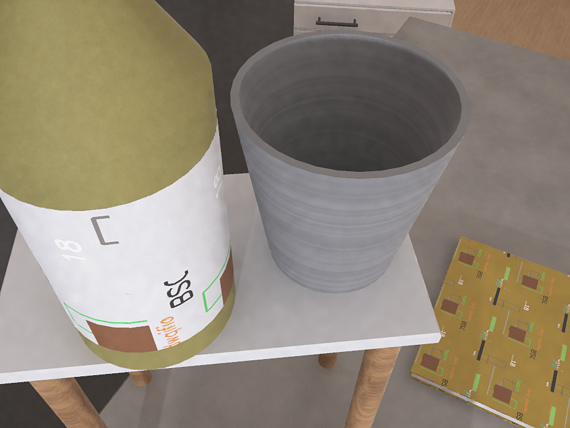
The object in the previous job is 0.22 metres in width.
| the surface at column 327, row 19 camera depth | 1.719 metres |
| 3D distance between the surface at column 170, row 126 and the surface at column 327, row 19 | 1.699 metres |
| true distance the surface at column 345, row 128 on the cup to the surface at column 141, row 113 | 0.129 metres |
